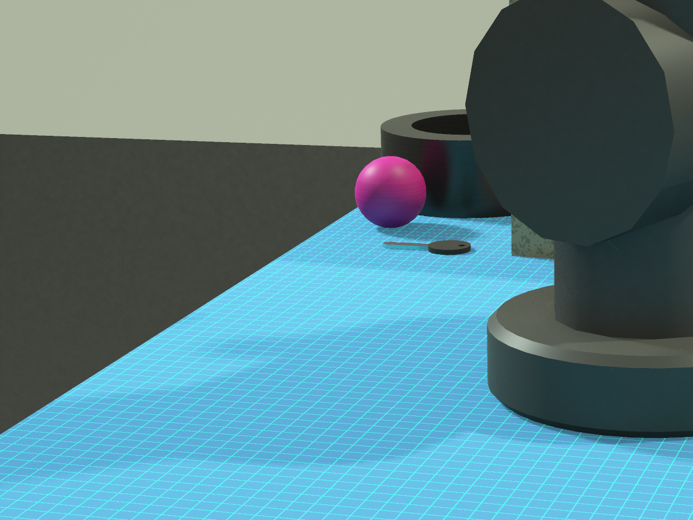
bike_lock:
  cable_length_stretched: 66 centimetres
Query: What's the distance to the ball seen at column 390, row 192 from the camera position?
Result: 122.7 centimetres
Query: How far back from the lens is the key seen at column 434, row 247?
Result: 118.7 centimetres
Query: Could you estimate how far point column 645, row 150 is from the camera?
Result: 82.5 centimetres
